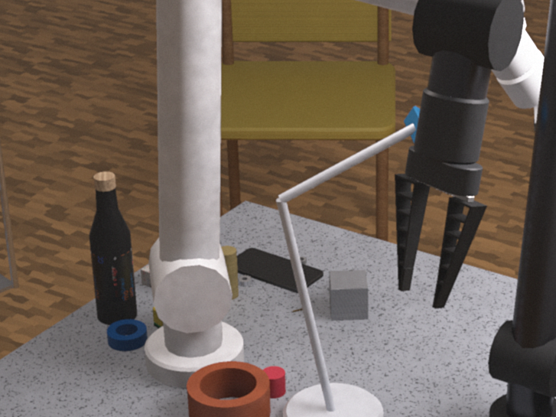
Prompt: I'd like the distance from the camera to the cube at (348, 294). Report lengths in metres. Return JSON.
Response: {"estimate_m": 2.15}

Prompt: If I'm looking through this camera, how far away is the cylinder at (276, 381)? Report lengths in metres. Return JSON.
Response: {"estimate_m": 1.98}

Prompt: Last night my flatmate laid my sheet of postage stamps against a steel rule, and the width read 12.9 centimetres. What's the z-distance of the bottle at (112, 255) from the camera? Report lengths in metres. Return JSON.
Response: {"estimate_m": 2.13}

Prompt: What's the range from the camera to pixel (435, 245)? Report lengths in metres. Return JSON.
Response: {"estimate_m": 3.7}

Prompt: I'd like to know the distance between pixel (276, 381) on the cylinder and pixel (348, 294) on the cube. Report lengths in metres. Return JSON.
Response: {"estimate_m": 0.22}

